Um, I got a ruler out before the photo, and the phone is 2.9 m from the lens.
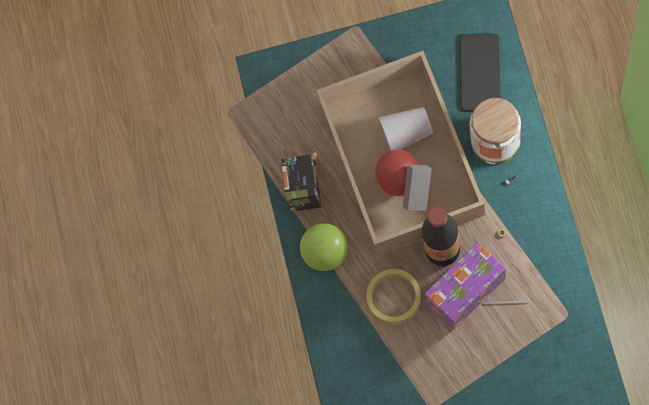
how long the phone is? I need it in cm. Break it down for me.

Distance ≈ 290.0 cm, as given
Edge pixels: (479, 34), (480, 102)
Apparent size = √((480 − 479)² + (102 − 34)²) = 68 px
Focal length ≈ 1640 px
Real size = distance × apparent size ÷ focal length = 290.0 × 68 ÷ 1640 = 12.0 cm
